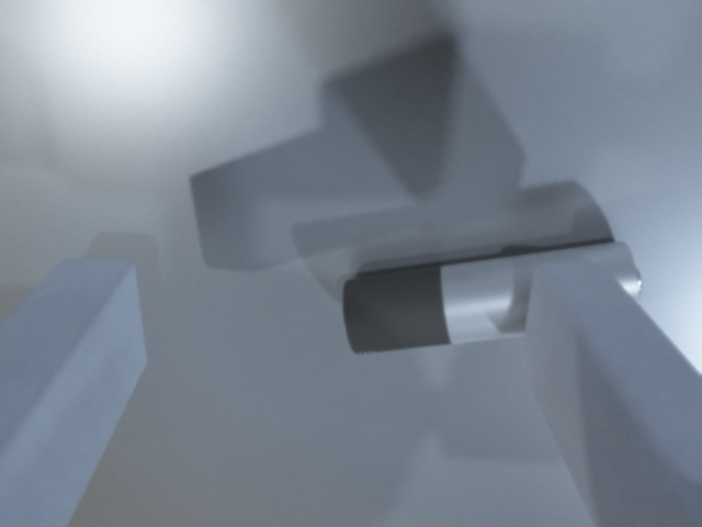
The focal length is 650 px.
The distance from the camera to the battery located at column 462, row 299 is 112 mm.
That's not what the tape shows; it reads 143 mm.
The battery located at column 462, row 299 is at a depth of 143 mm.
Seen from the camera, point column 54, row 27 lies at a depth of 140 mm.
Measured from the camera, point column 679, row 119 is 134 mm away.
